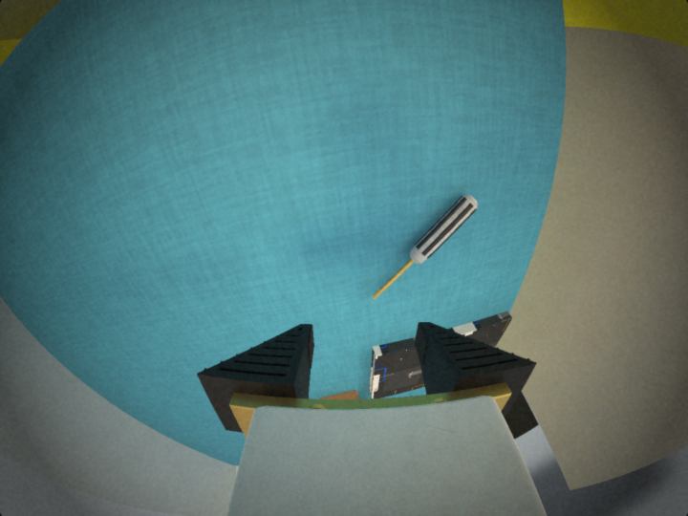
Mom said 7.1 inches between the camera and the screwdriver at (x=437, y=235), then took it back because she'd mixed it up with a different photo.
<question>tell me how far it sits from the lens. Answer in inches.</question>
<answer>Estimated at 8 inches.</answer>
